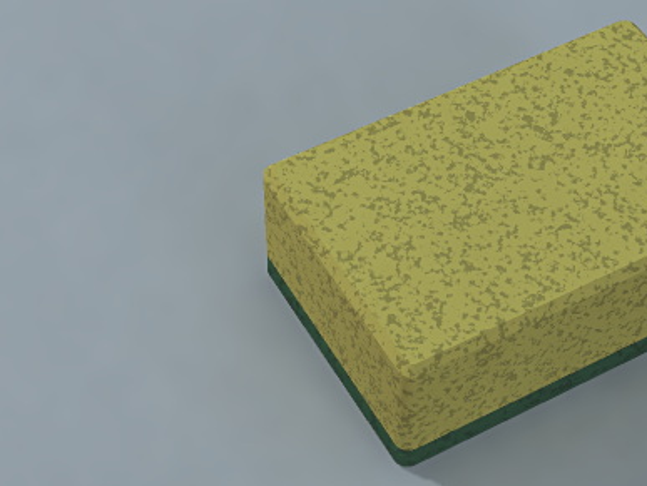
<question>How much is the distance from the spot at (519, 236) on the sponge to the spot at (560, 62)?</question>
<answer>5.5 cm</answer>
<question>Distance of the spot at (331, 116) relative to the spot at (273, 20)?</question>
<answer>3.8 cm</answer>
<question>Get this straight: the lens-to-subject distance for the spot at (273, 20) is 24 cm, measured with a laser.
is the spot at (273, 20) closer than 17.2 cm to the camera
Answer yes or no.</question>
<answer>No</answer>
